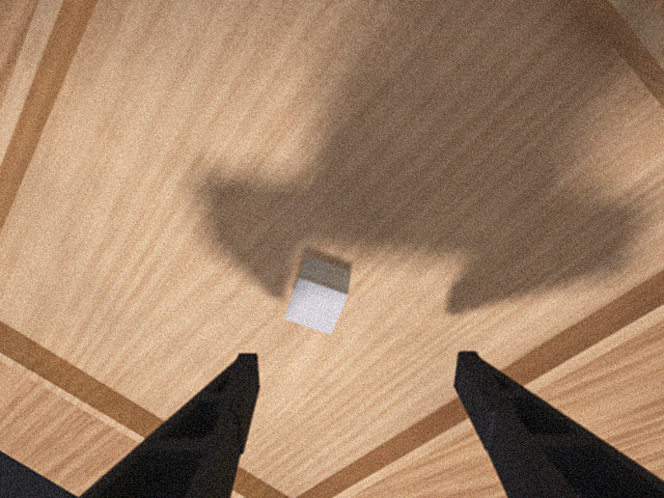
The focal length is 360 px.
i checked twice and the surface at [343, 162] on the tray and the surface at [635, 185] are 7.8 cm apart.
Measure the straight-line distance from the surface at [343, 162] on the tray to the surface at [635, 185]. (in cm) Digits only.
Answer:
7.8
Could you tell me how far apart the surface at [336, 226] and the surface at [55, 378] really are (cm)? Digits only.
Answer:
13.1
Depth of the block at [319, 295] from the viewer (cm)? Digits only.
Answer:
10.7
